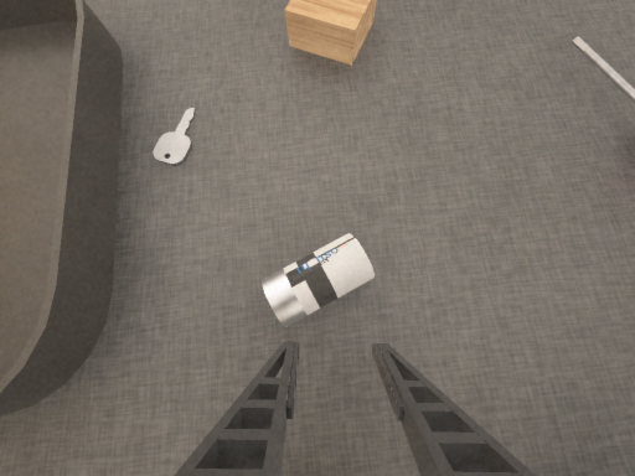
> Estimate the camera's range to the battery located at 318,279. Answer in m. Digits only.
0.12
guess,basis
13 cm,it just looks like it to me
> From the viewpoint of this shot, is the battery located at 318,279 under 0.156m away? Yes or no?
yes
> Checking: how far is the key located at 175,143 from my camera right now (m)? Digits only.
0.169
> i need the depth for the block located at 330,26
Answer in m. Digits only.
0.166
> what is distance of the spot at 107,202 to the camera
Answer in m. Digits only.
0.155
